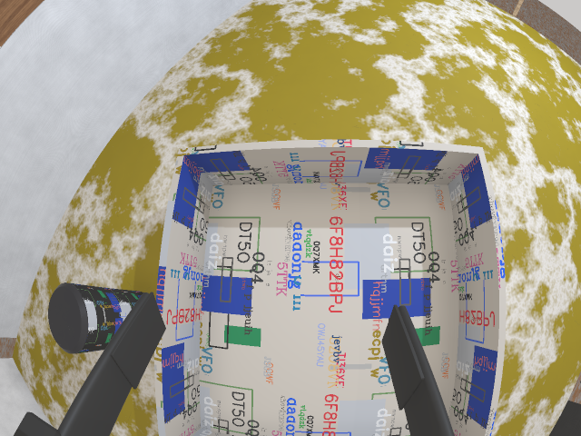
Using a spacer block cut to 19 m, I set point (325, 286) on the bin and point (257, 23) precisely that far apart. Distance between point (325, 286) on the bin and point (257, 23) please 19 m can't be right. It looks like about 18.8 inches.
